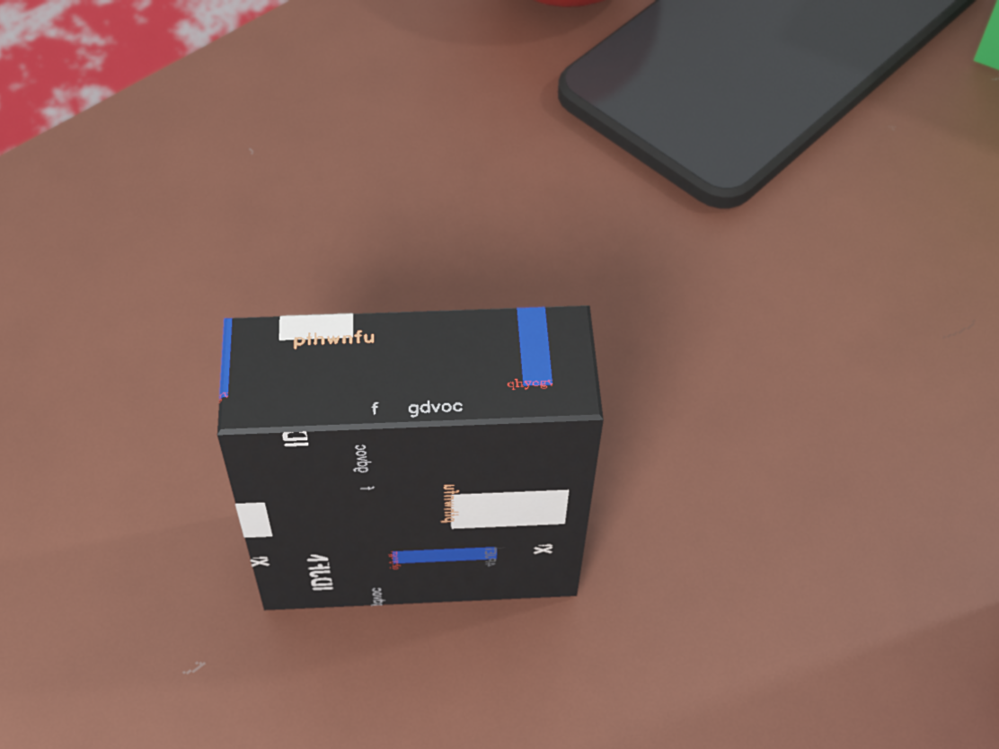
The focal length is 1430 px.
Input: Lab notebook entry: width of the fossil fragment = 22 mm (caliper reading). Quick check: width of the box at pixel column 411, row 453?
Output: about 74 mm
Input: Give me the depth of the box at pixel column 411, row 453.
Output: about 284 mm
